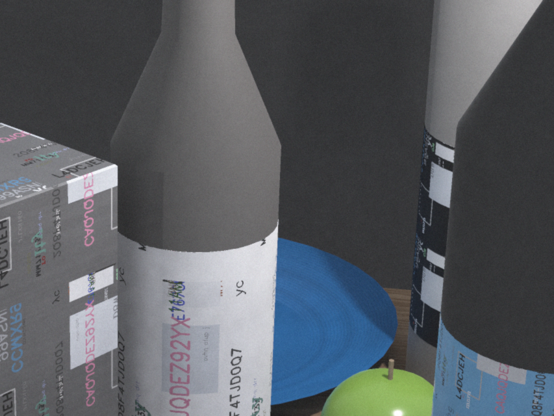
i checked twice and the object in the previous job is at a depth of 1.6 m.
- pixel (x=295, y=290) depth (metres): 0.97
